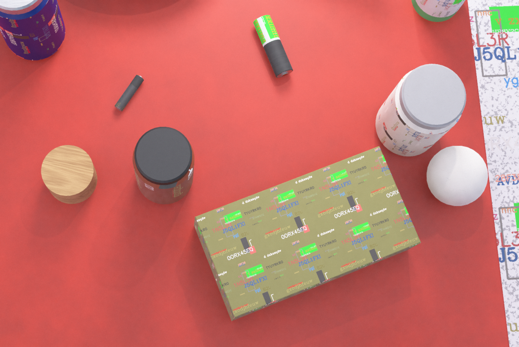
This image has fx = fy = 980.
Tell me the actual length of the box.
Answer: Roughly 8.5 inches.
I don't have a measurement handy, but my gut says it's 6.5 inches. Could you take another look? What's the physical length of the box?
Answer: Roughly 8.5 inches.
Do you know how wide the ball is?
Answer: Roughly 2.6 inches.
